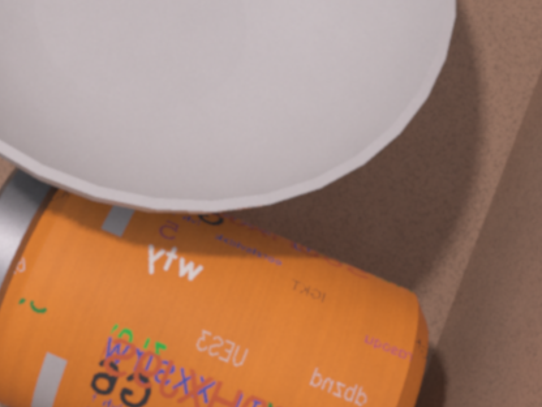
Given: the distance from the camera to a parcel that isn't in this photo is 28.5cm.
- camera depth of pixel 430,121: 35.8cm
